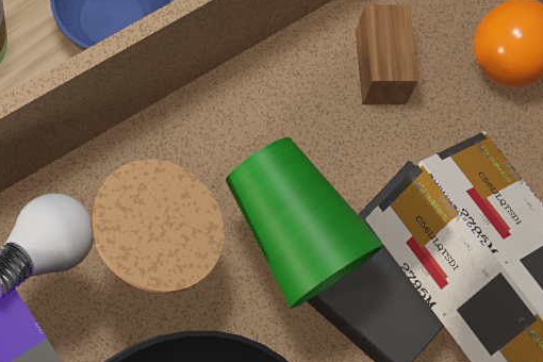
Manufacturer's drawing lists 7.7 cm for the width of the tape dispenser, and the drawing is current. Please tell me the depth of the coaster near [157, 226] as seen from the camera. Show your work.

Real size ≈ 8.7 cm
Edges: (108, 177), (205, 275)
Apparent size = √((205 − 108)² + (275 − 177)²) = 138 px
Focal length ≈ 1320 px
Distance = focal length × real size / apparent size = 1320 × 8.7 / 138 = 83.2 cm
